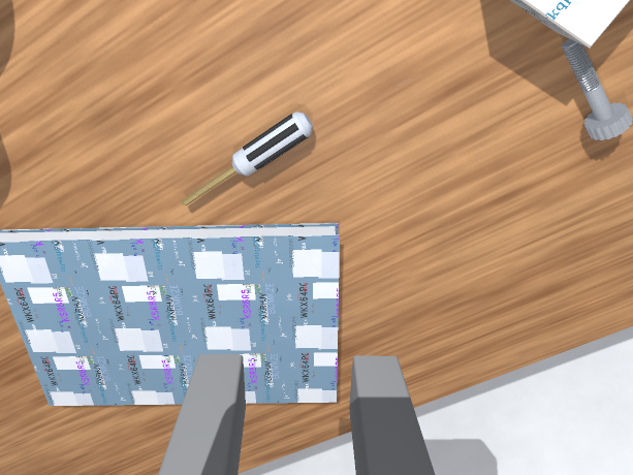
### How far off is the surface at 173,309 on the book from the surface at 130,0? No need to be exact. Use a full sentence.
The distance from the surface at 173,309 on the book to the surface at 130,0 is 17 cm.

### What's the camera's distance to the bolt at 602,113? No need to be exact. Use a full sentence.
The bolt at 602,113 is at a depth of 25 cm.

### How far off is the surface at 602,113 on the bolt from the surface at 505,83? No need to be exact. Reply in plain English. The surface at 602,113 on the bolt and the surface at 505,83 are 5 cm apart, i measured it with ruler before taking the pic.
Straight-line distance, the surface at 602,113 on the bolt to the surface at 505,83: 5 cm.

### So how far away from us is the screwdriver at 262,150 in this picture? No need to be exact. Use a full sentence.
The camera sees the screwdriver at 262,150 at a depth of 27 cm.

